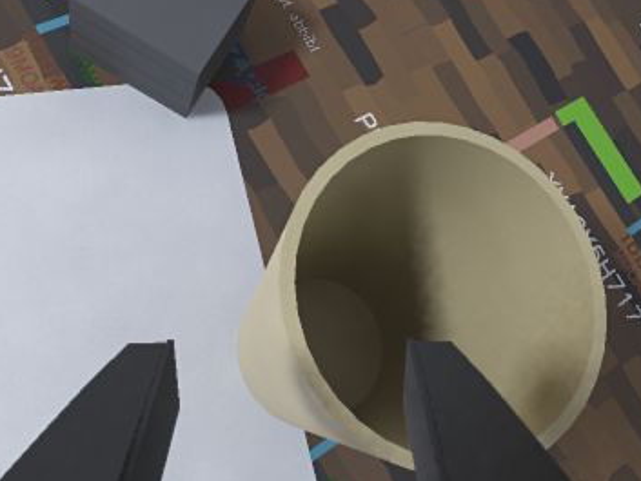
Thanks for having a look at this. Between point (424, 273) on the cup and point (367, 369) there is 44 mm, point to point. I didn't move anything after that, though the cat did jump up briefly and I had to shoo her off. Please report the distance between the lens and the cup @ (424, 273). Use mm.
204
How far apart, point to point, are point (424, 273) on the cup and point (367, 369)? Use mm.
44
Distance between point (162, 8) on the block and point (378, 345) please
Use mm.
123
